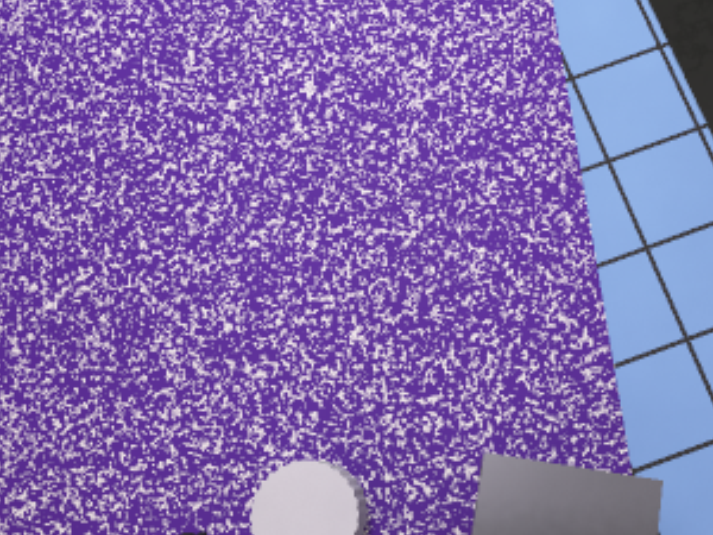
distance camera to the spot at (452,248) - 0.3 m.
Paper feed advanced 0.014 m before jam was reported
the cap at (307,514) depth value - 0.258 m.
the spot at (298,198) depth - 0.316 m.
